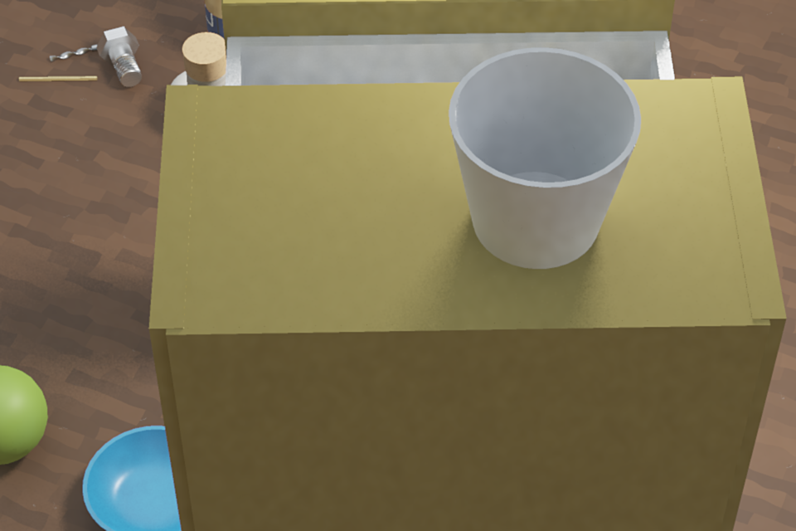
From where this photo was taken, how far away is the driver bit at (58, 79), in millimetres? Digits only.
1729

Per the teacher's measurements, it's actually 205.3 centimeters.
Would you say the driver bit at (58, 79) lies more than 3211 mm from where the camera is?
No

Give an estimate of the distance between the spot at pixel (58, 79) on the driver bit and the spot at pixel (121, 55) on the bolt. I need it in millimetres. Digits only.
73

